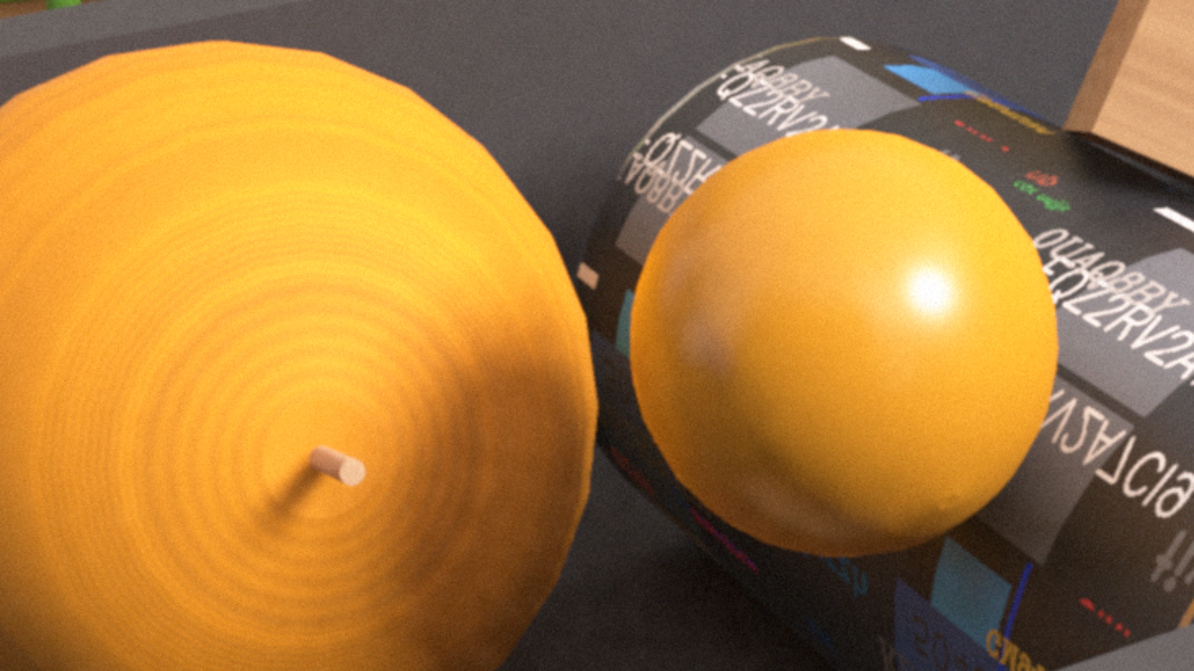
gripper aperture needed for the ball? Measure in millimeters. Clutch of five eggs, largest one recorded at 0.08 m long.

about 39 millimeters

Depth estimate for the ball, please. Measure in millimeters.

about 243 millimeters

